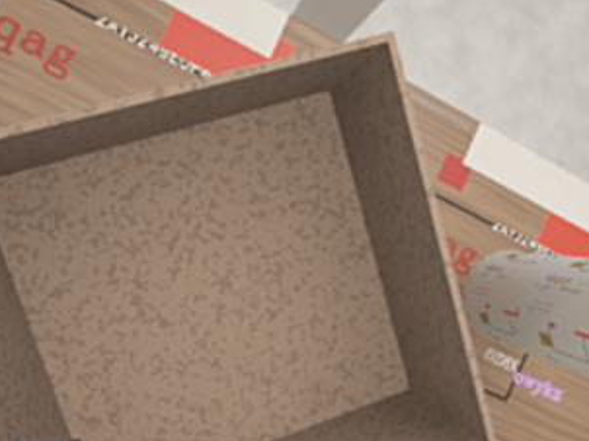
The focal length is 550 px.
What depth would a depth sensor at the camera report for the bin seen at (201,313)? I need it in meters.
0.287 metres

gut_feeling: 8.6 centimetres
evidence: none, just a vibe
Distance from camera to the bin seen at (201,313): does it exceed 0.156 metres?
Yep

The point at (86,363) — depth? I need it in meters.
0.276 metres

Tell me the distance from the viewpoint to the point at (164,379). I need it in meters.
0.283 metres

